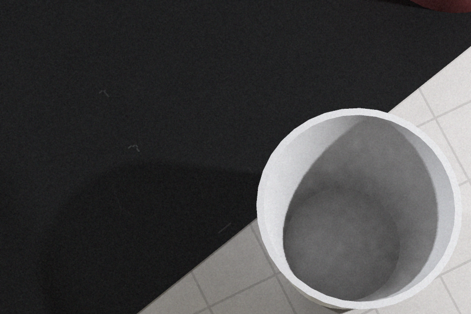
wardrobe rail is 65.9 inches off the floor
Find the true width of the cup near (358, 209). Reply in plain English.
The span of the cup near (358, 209) from edge to edge is 3.3 inches.
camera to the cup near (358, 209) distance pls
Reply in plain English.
The cup near (358, 209) has a depth from the camera of 25.1 inches.
